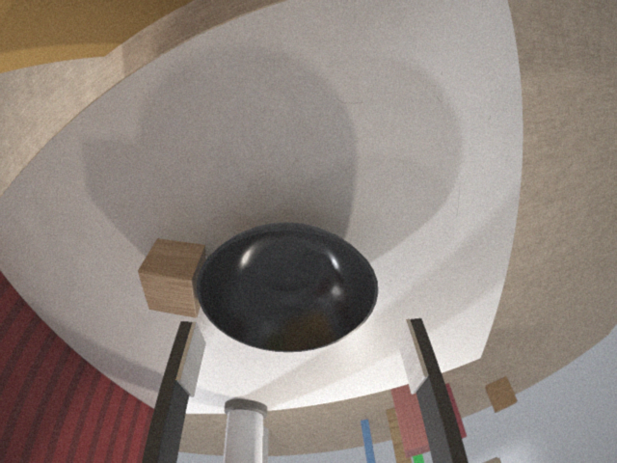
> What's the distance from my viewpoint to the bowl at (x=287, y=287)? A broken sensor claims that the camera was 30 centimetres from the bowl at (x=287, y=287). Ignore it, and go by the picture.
28.4 centimetres
